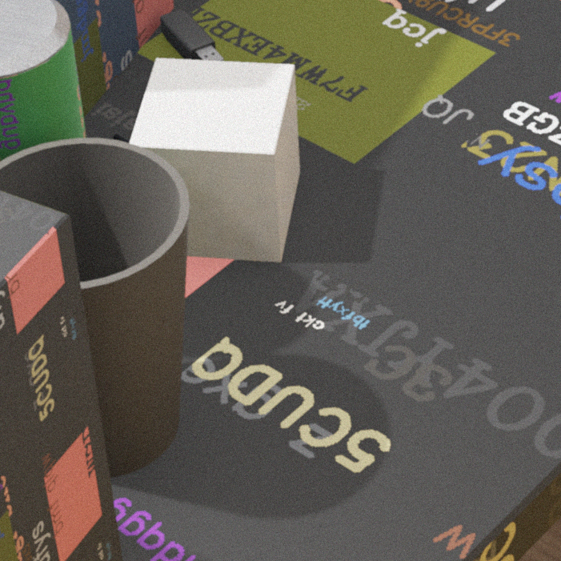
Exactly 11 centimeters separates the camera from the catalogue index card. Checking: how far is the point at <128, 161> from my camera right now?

Approx. 68.2 centimeters

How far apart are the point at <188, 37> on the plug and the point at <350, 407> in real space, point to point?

Approx. 22.9 centimeters

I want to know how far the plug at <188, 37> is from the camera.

Approx. 88.1 centimeters

